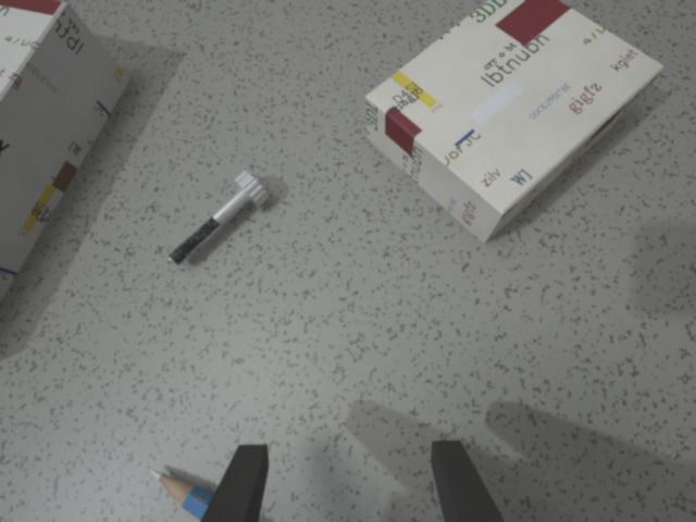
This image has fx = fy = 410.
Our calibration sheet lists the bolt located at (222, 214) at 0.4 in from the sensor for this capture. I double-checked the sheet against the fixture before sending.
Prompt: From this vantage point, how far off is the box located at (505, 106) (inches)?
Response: 5 in

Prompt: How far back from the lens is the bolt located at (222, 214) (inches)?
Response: I think there's been a mix-up: it looks like 6 in, not 0.4 in.

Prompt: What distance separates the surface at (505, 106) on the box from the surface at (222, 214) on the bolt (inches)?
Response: 4 in

